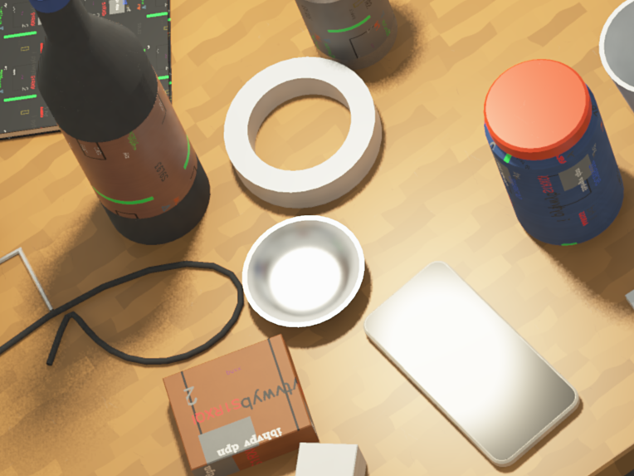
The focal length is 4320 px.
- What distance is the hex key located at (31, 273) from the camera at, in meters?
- 3.08 meters.
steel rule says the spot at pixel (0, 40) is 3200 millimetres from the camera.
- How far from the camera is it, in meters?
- 3.2 meters.
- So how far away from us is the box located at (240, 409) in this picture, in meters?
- 2.99 meters.
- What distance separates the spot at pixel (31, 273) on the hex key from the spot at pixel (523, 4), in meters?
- 0.4 meters.
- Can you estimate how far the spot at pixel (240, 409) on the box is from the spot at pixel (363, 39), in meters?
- 0.3 meters.
